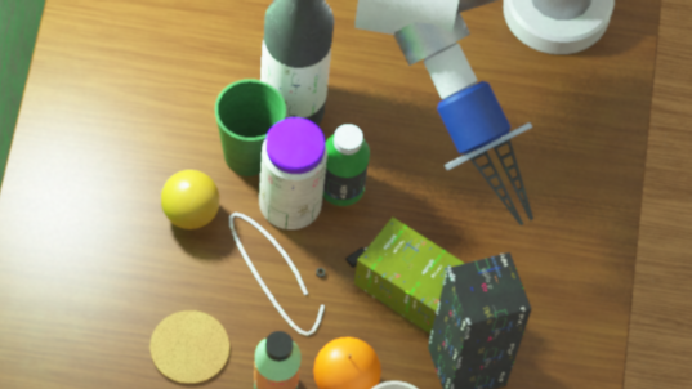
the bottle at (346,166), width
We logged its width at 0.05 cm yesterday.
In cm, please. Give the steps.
0.05 cm can't be right, so I'll go by the picture.
Distance from the camera ≈ 242.5 cm
Opposite edges: (326, 164), (367, 167)
Size in the image = √((367 - 326)² + (167 - 164)²) = 41 px
Focal length ≈ 2180 px
Physical size = distance from the camera × size in the image / focal length = 242.5 × 41 / 2180 = 4.6 cm
